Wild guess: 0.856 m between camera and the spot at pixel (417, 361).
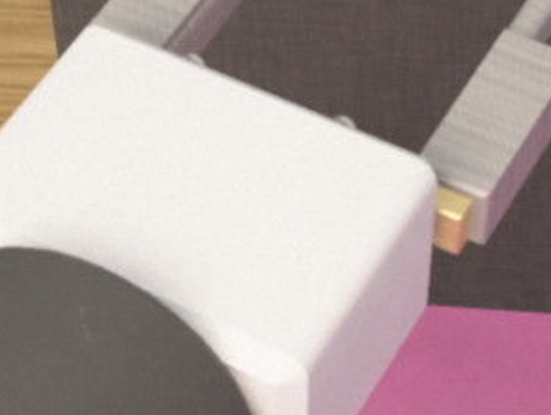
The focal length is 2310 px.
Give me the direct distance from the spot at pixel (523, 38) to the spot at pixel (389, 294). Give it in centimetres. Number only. 7.1
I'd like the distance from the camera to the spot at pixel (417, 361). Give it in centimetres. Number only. 76.5
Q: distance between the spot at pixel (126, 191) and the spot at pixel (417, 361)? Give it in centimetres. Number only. 34.5
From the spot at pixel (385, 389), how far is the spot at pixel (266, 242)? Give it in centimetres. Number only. 33.8
